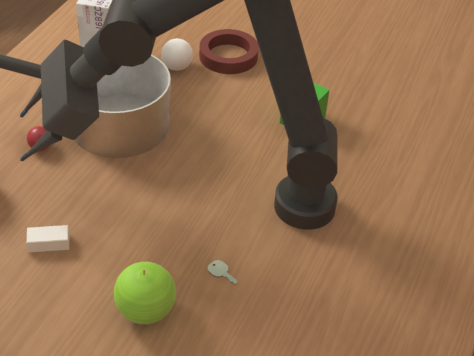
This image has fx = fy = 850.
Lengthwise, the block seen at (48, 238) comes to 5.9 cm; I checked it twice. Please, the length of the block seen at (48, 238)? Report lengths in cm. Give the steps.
Actual size ≈ 5.9 cm (as stated)
No estimate is needed, so the answer is 5.9 cm.
